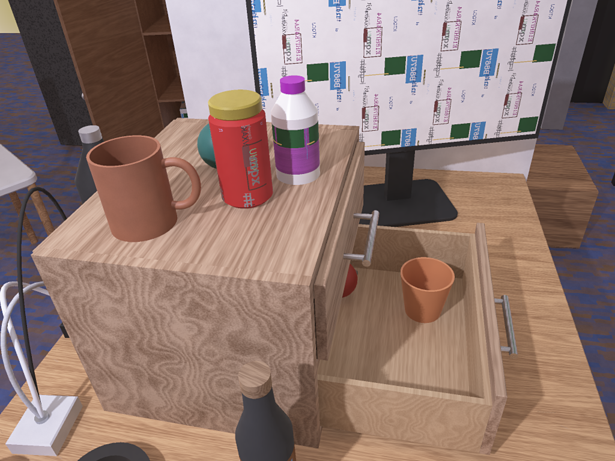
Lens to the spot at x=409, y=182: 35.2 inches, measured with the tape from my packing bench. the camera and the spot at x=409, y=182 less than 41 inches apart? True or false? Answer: True.
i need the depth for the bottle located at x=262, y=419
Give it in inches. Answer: 15.3 inches.
